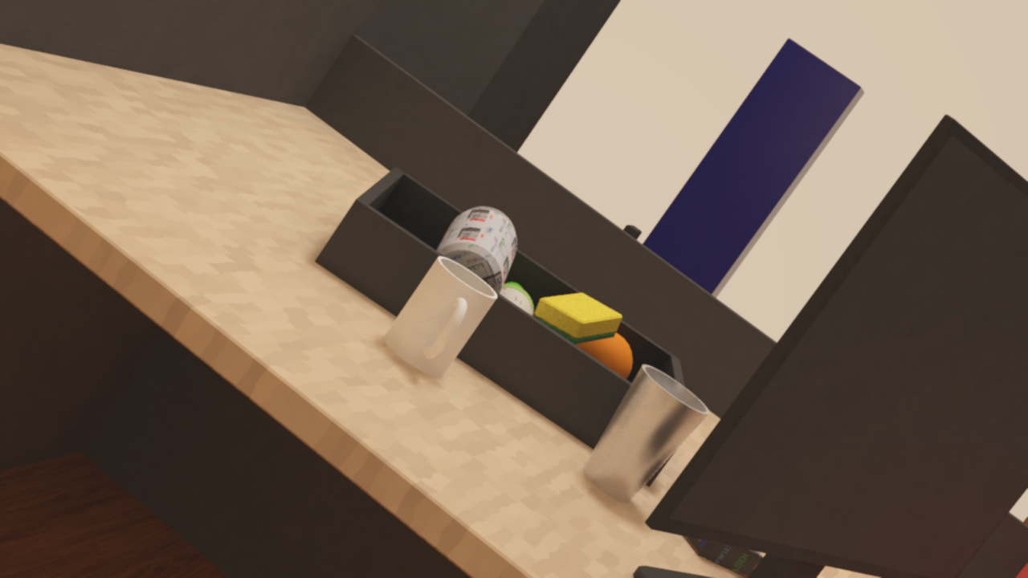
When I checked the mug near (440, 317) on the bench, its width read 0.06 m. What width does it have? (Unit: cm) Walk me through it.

Real span = 6.0 cm (from the question)
There's nothing to calculate: the width is 6.0 cm.
